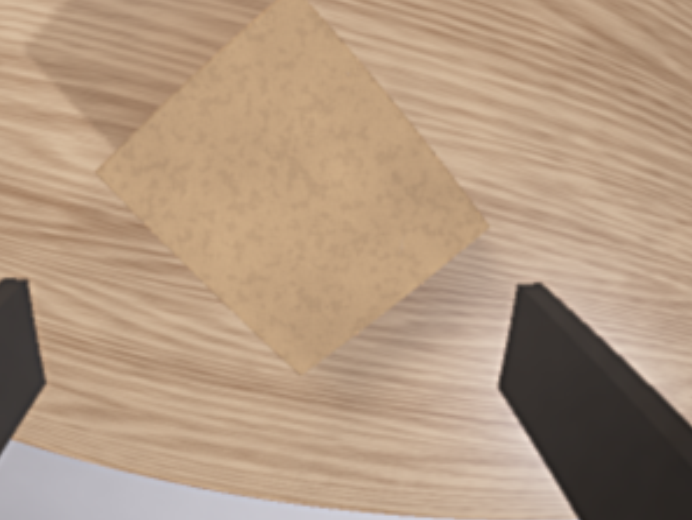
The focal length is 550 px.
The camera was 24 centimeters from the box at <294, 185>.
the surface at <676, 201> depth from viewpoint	33.7 centimeters
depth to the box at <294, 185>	24 centimeters
